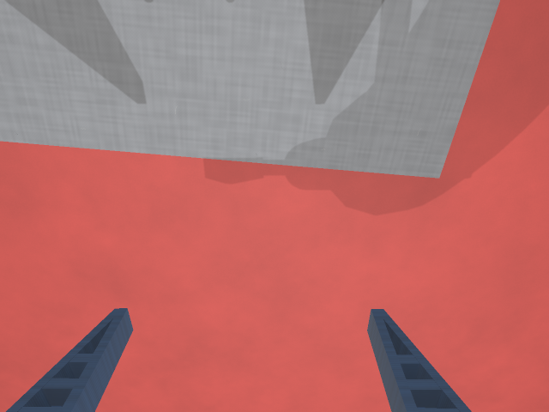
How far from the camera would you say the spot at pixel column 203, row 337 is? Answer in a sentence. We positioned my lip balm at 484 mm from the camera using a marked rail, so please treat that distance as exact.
It's about 317 mm away.
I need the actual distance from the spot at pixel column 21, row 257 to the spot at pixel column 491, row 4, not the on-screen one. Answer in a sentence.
It comes to 377 mm.
